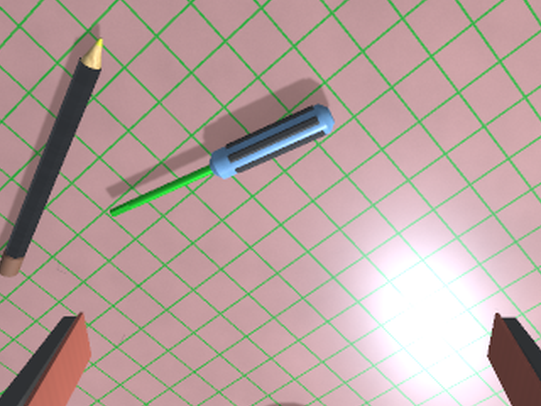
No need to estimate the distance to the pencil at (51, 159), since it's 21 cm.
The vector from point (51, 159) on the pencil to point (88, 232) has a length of 4 cm.
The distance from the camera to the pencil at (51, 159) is 21 cm.
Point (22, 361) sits 28 cm from the camera.
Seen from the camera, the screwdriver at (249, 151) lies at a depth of 20 cm.
